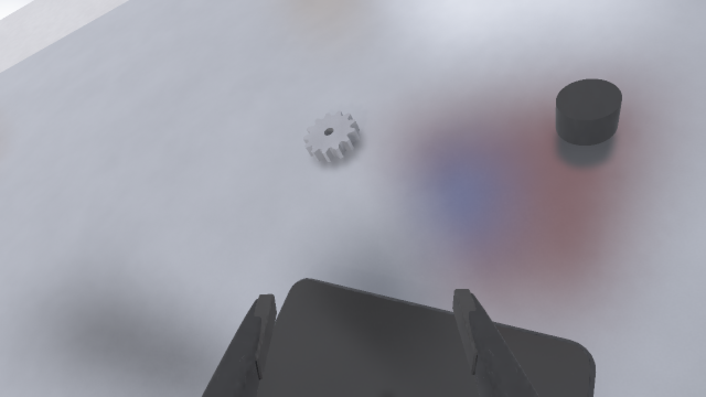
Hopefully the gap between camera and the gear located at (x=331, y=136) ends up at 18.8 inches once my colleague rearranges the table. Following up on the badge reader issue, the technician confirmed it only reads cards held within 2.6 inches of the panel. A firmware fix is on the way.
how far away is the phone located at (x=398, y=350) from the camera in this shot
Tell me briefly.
Around 7.5 inches.

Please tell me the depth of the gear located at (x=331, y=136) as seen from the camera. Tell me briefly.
The camera is 11.4 inches from the gear located at (x=331, y=136).

